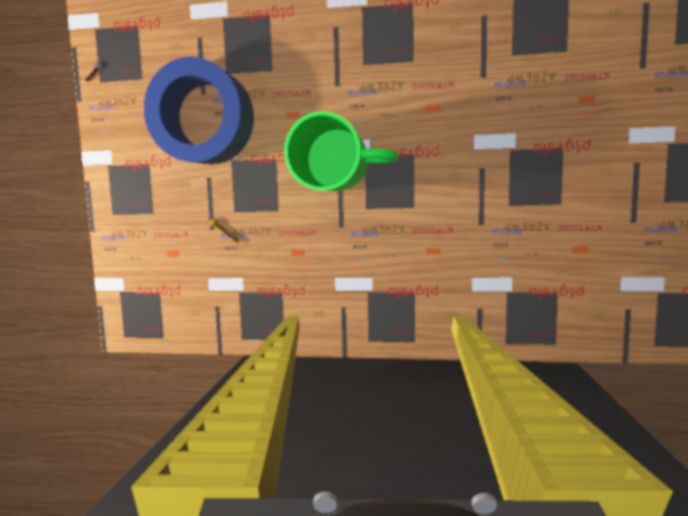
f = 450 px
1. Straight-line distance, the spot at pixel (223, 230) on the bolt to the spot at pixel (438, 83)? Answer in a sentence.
The distance is about 31 centimeters.
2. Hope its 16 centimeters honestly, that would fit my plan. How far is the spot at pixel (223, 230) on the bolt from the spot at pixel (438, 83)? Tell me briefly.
approx 31 centimeters
